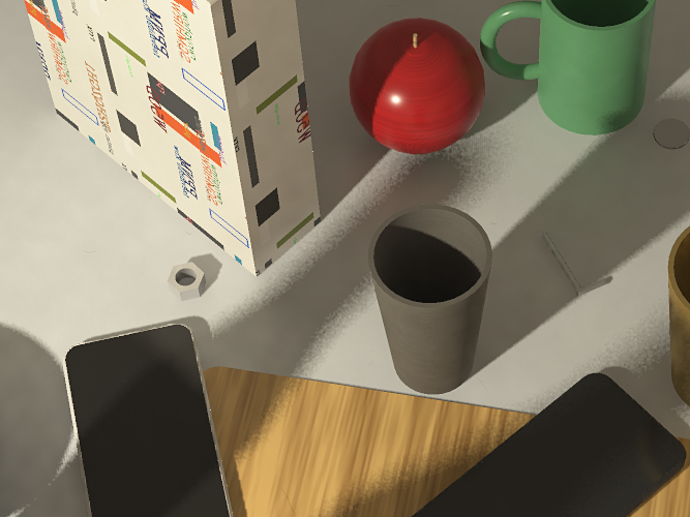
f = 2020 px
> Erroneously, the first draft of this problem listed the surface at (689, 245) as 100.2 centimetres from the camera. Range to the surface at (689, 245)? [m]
The camera is 1.084 m from the surface at (689, 245).
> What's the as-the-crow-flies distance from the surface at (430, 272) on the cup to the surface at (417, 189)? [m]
Straight line: 0.111 m.
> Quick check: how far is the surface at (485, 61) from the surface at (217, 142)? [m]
Looks like 0.208 m.
